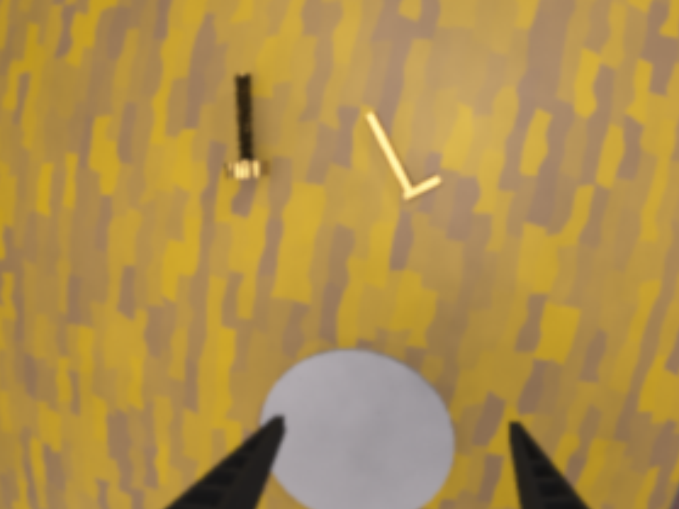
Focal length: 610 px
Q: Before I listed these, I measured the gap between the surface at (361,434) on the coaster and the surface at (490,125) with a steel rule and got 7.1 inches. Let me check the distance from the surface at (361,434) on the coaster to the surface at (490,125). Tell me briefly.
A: According to the information above, 7.1 inches.
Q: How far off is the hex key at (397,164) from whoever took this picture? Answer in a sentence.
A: That's 11.7 inches.
